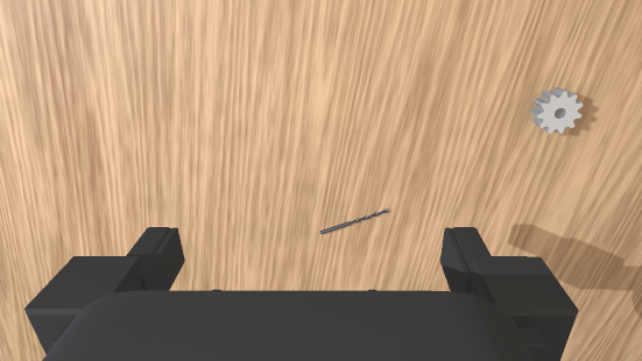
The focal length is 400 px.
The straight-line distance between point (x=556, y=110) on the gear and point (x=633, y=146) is 6.6 centimetres.
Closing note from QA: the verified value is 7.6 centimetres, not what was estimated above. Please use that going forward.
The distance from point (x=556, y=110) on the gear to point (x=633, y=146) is 7.6 centimetres.
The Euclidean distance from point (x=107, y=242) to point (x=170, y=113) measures 14.4 centimetres.
